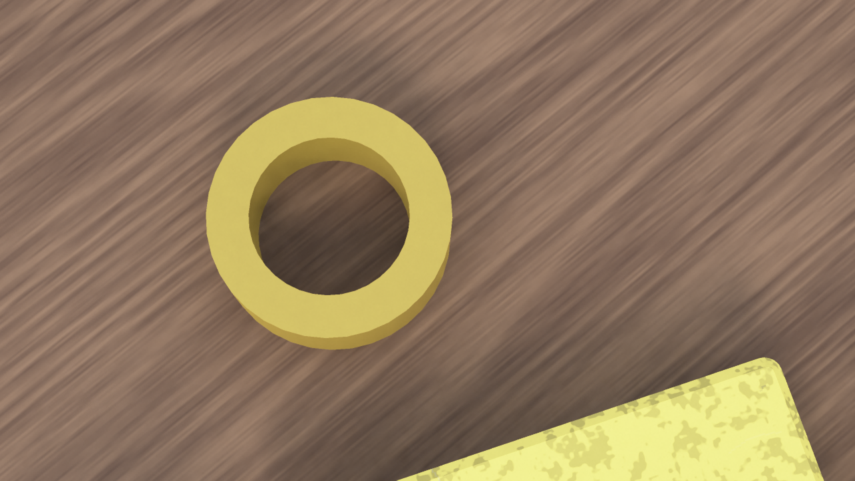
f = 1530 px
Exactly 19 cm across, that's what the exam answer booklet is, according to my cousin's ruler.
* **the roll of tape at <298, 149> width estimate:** 5 cm
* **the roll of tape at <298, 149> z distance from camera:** 31 cm
